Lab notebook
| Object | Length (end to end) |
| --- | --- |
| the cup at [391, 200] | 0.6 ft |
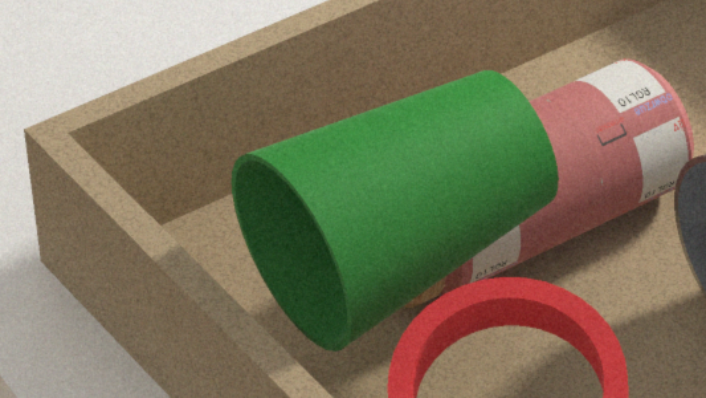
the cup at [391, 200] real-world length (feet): 0.6
